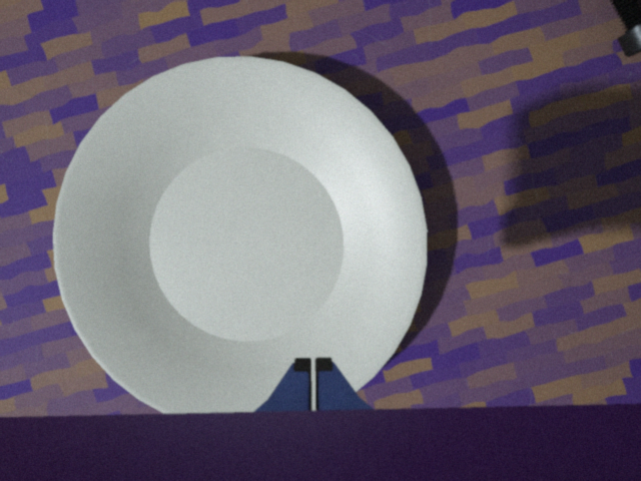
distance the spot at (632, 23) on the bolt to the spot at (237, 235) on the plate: 9 inches
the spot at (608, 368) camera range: 10 inches
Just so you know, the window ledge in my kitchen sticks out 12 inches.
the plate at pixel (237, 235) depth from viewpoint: 9 inches
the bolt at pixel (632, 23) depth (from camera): 9 inches
